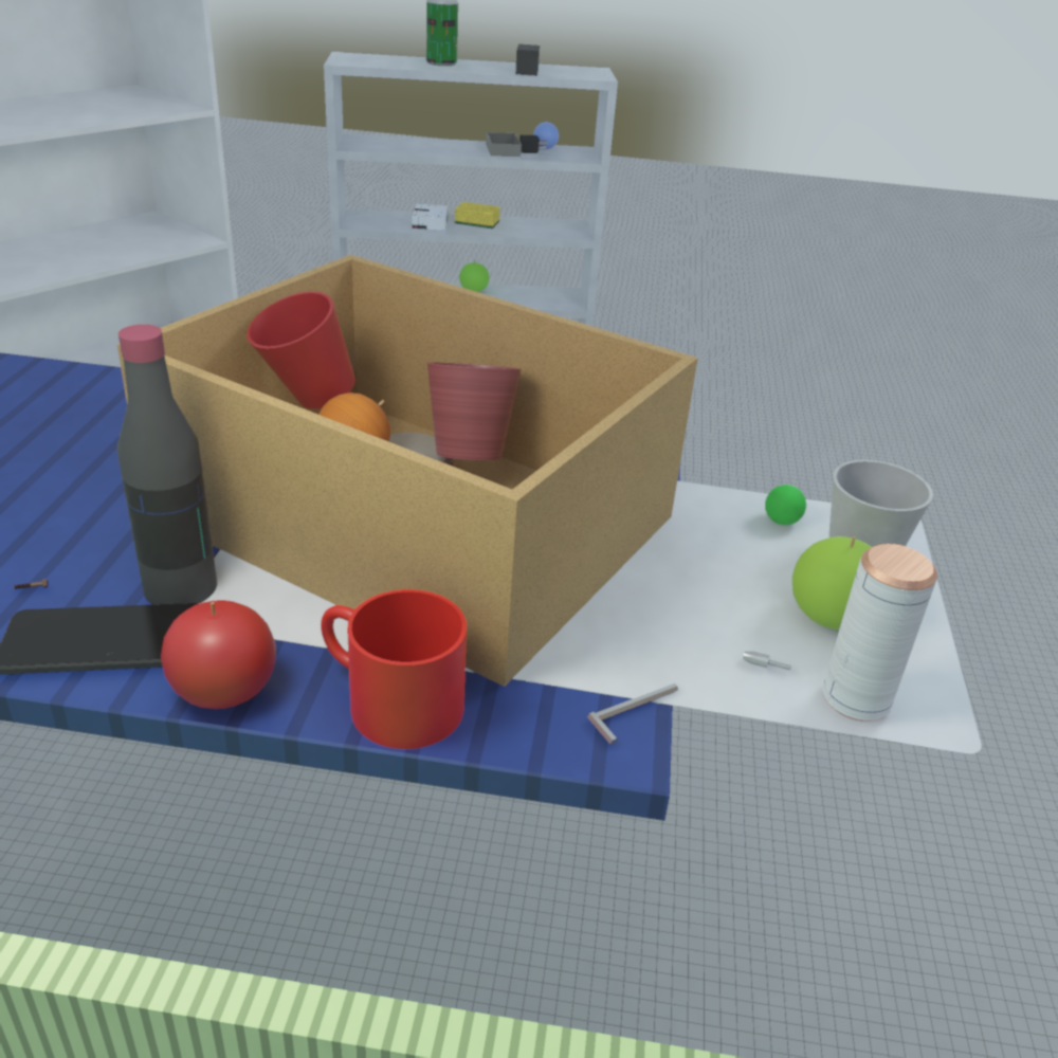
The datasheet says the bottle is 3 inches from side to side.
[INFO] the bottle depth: 40 inches
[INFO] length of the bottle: 12 inches
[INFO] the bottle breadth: 3 inches
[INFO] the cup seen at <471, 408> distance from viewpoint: 49 inches
